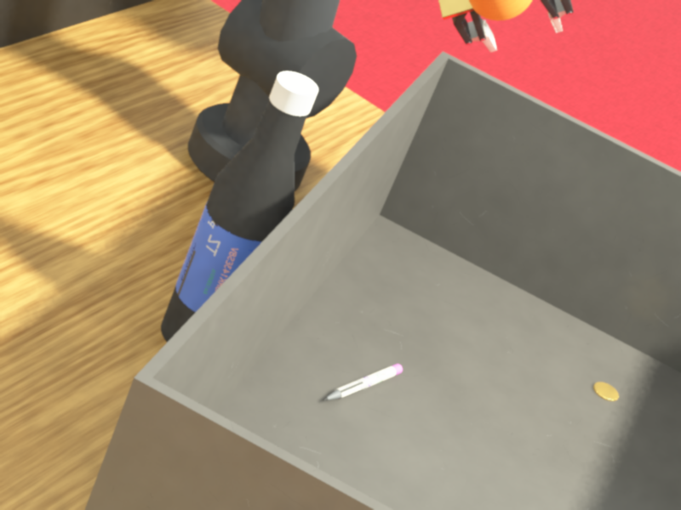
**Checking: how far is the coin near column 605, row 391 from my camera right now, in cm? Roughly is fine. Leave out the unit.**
146

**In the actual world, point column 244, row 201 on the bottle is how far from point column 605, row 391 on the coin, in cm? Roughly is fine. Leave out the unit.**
40

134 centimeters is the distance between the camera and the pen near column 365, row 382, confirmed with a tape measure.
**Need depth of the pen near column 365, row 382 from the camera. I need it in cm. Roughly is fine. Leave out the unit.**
134

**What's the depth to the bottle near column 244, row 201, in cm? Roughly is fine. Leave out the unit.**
123

